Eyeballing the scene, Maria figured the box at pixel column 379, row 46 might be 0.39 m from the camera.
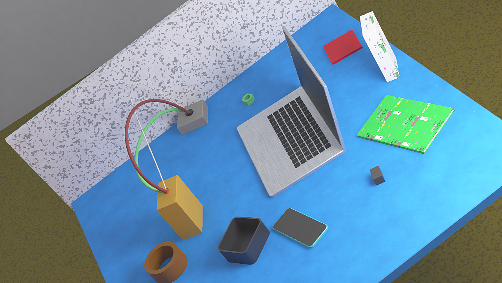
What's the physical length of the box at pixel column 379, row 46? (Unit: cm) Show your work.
Distance ~ 228.4 cm
Endpoints: (363, 15), (395, 78)
Apparent span = sqrt((395 - 363)**2 + (78 - 15)**2) = 71 px
Focal length ~ 850 px
Physical span = distance * apparent span / focal length = 228.4 * 71 / 850 = 19.1 cm
